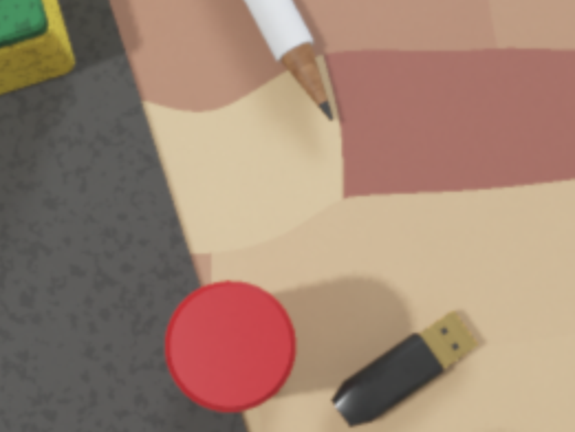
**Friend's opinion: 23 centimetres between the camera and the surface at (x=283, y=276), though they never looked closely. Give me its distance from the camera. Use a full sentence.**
The depth of the surface at (x=283, y=276) is 26.7 centimetres.

